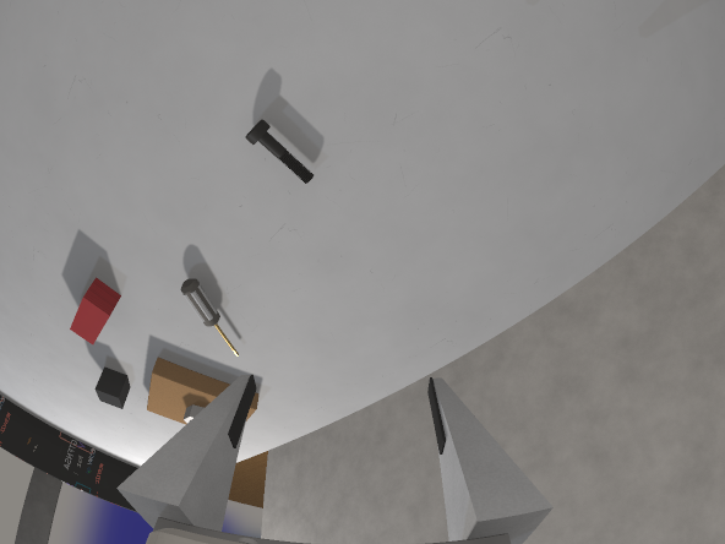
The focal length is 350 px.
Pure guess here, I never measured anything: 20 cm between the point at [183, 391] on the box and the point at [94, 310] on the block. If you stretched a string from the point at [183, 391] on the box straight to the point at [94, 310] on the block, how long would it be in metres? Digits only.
0.145

